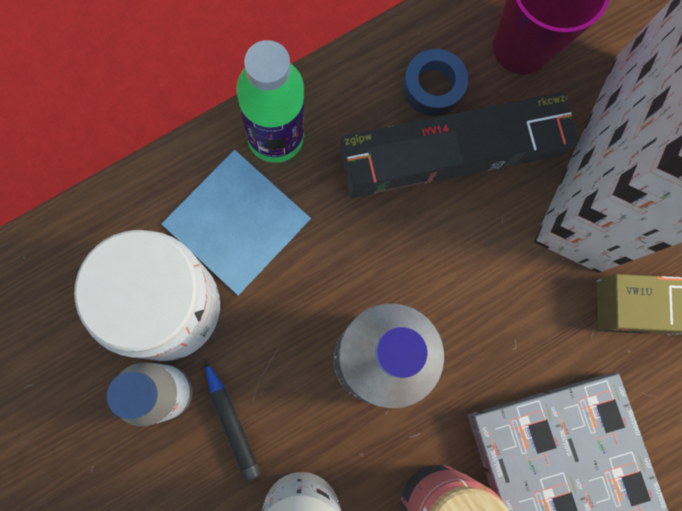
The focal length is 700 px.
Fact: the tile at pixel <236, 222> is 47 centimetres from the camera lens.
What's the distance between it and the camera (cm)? The depth of the tile at pixel <236, 222> is 47 centimetres.
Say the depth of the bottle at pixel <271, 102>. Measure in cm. The distance between the lens and the bottle at pixel <271, 102> is 39.1 centimetres.
